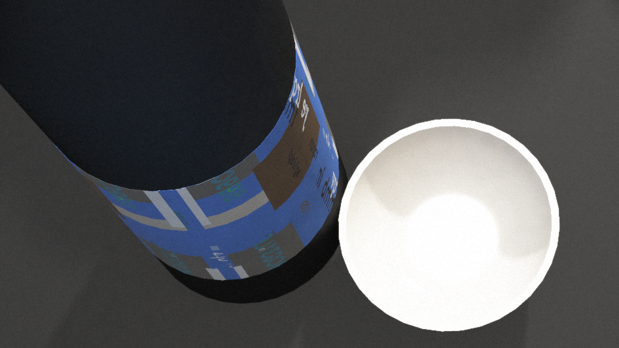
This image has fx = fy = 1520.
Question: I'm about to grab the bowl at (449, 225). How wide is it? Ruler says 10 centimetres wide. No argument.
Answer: 10 centimetres.

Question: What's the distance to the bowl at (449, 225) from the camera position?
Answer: Around 71.6 centimetres.

